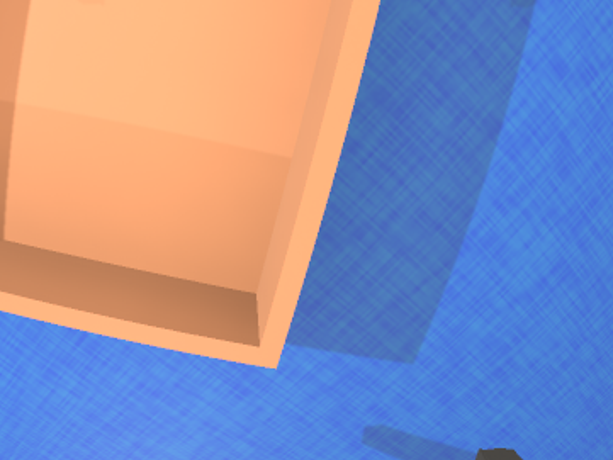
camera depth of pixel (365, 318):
181 millimetres
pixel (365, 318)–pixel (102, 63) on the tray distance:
115 millimetres
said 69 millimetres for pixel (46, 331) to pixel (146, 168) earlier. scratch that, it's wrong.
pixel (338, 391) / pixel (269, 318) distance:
67 millimetres
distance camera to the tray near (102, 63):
139 millimetres
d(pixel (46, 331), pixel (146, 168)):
71 millimetres
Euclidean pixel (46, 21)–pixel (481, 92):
129 millimetres
